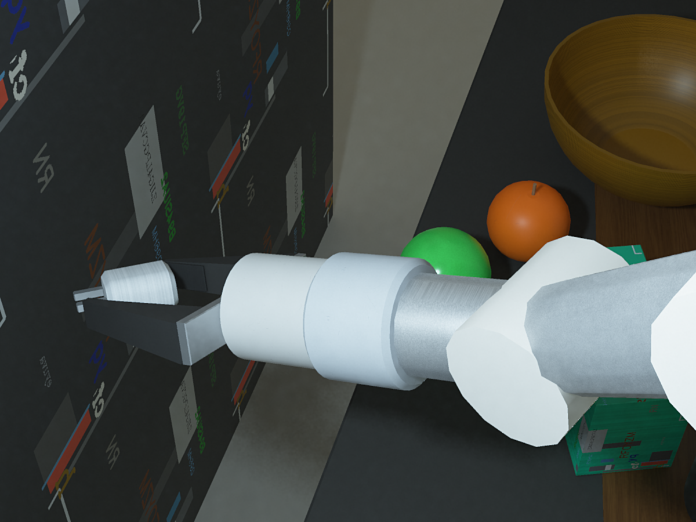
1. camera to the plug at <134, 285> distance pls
680 millimetres
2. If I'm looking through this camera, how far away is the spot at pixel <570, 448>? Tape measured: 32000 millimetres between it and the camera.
That 32000 millimetres doesn't fit this picture. I'd estimate 784 millimetres.
